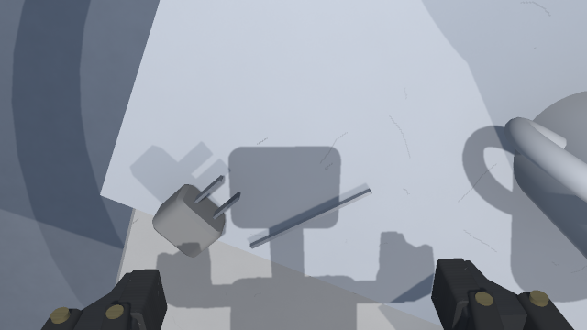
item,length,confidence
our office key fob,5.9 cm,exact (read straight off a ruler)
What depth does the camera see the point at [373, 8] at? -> Depth: 18.6 cm.
